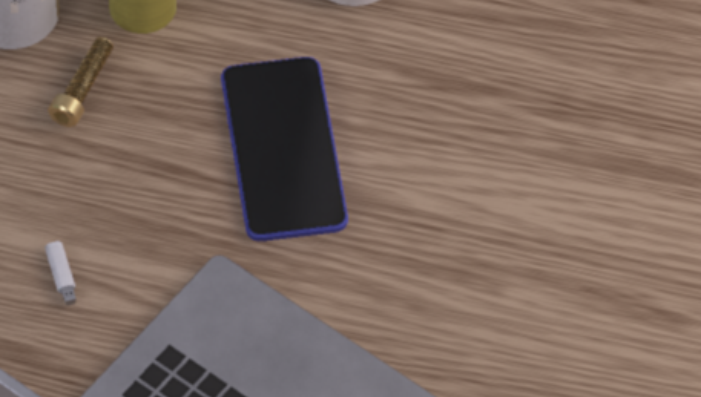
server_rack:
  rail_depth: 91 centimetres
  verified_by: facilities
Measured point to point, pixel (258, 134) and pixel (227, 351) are 19 centimetres apart.
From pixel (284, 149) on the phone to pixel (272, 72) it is 7 centimetres.
